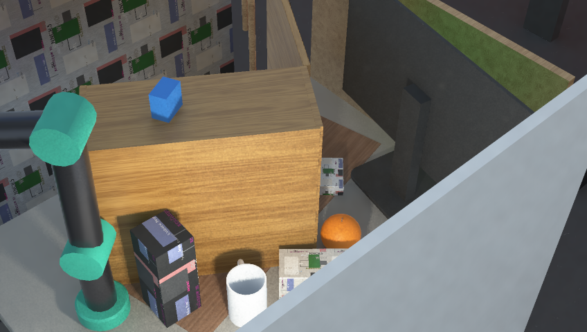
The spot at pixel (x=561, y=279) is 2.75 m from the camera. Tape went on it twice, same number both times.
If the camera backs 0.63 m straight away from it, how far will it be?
3.38 m.
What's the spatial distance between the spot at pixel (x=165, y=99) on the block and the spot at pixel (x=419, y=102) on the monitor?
About 0.49 m.
